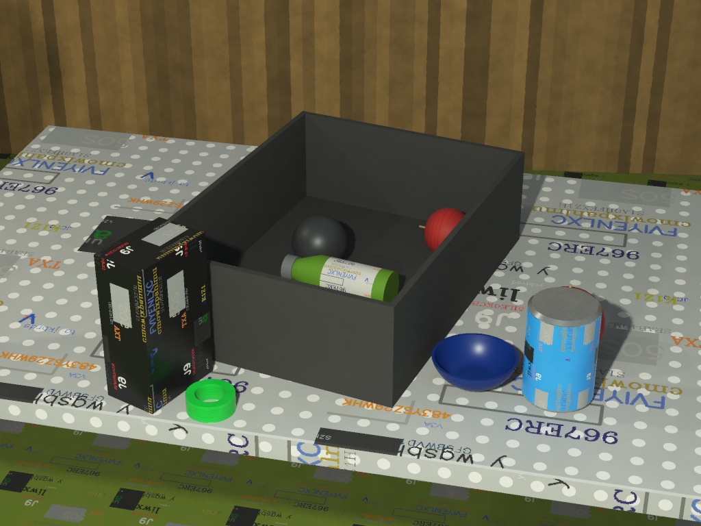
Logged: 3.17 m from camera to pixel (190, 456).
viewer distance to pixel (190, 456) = 3.17 m
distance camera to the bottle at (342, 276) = 1.73 m
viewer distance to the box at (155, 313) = 1.5 m
